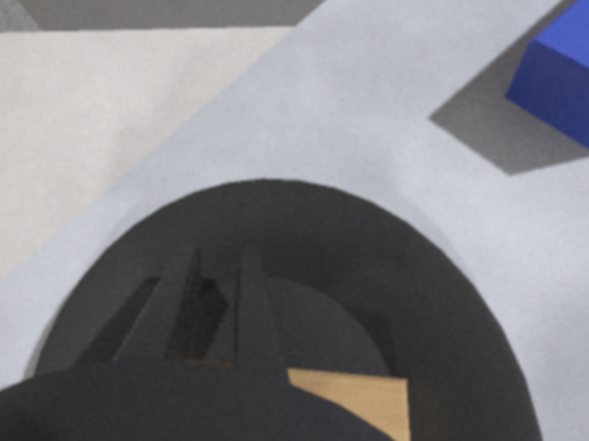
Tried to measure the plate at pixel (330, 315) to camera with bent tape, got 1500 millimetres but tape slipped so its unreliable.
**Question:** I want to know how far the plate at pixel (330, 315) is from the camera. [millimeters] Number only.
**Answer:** 170

